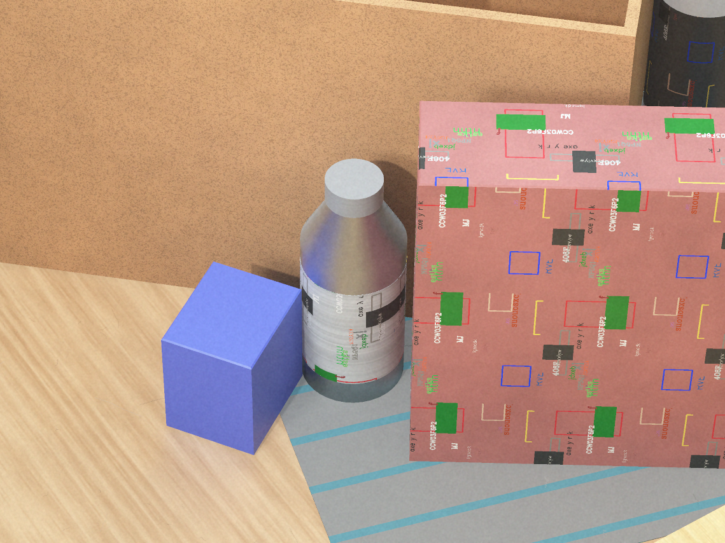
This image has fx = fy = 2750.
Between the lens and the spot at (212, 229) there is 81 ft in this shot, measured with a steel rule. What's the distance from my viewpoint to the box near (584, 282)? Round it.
4 ft
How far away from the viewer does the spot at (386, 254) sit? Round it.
5 ft
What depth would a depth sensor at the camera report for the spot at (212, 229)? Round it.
81 ft can't be right. It looks like about 5 ft.
